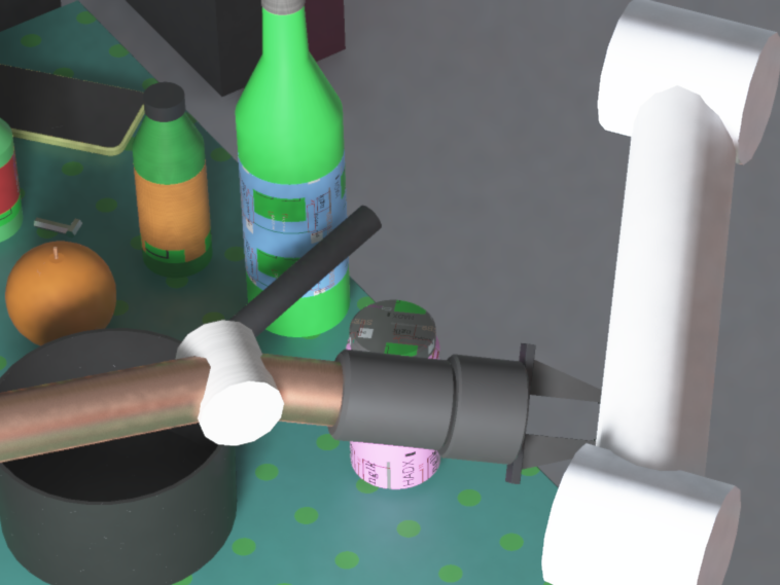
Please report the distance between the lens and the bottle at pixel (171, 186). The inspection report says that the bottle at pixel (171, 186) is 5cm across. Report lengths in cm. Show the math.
Actual span = 5.0 cm, as given
Endpoints: (134, 182), (206, 177)
Span in the image = sqrt((206 - 134)^2 + (182 - 177)^2) = 72 px
Focal length: about 3440 px
Distance from the camera = focal length * actual span / span in the image = 3440 * 5.0 / 72 = 238.9 cm
